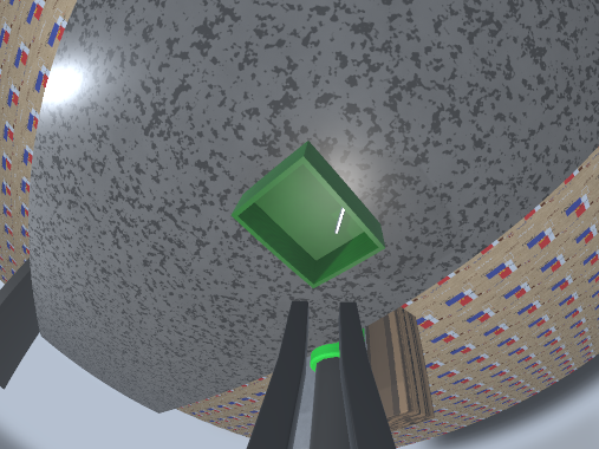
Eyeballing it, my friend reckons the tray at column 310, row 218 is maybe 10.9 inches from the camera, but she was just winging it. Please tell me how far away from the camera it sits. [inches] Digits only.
11.6
